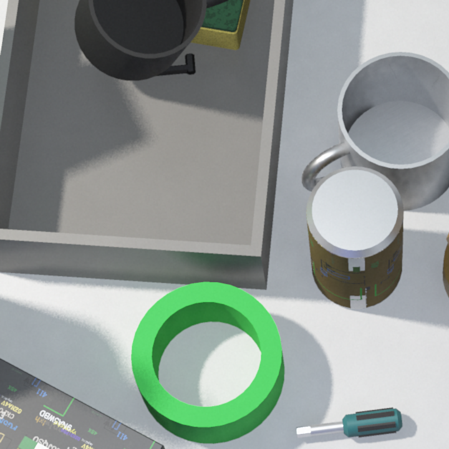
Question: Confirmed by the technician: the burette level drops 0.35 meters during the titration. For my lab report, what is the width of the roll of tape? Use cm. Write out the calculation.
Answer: Distance ≈ 147.8 cm
Edge pixels: (138, 386), (280, 339)
Size in pixels = √((280 - 138)² + (386 - 339)²) = 150 px
Focal length ≈ 2130 px
True size = distance · size in pixels / focal length = 147.8 · 150 / 2130 = 10.4 cm
